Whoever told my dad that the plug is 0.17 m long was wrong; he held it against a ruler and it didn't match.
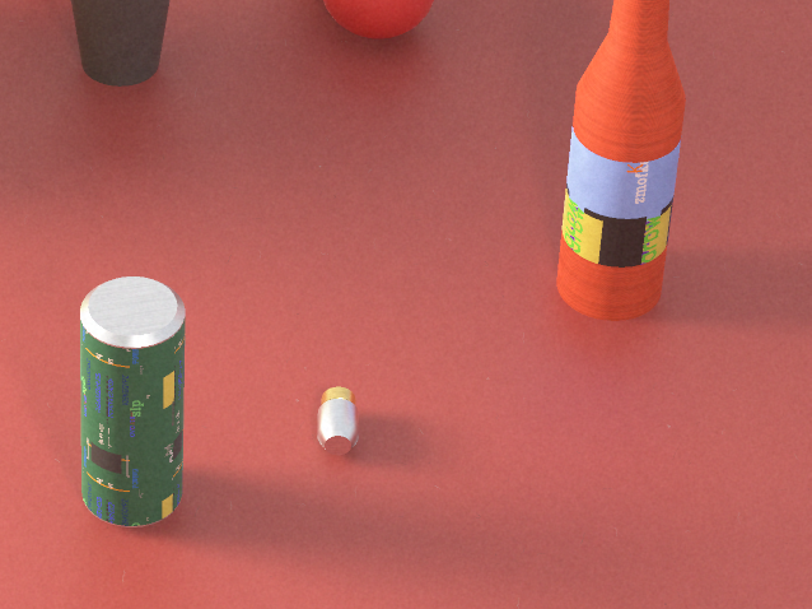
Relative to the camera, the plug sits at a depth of 1.78 m.
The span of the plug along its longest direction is 0.04 m.
